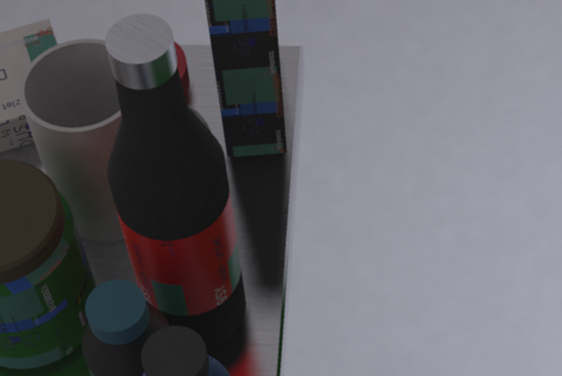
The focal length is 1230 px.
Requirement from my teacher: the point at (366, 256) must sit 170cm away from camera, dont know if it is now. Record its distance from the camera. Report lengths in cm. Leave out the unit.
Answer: 178.4
